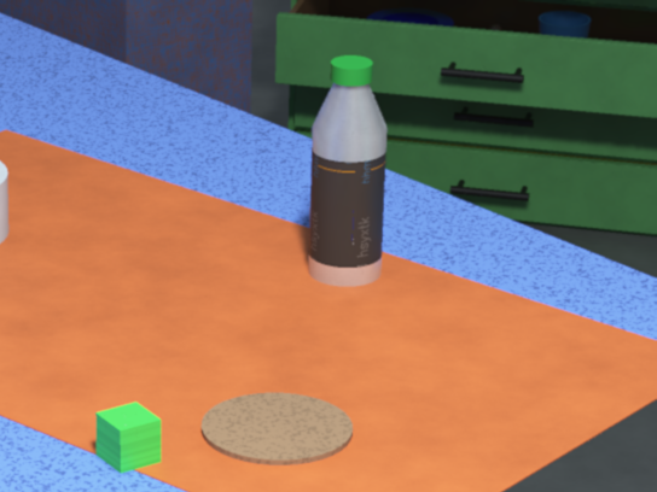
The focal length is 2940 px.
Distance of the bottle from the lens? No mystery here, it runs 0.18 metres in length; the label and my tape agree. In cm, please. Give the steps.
Physical size: about 18.0 cm (from the question)
Opposite edges: (344, 286), (351, 56)
Size in pixels = sqrt((351 - 344)^2 + (286 - 56)^2) = 230 px
Distance = focal length * physical size / size in pixels = 2940 * 18.0 / 230 = 230.1 cm
